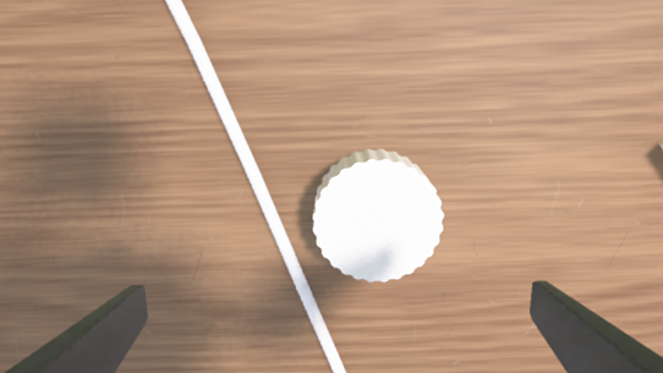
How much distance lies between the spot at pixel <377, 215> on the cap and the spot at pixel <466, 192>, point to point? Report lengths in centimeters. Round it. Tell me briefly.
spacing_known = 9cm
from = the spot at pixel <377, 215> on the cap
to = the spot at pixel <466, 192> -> 9cm
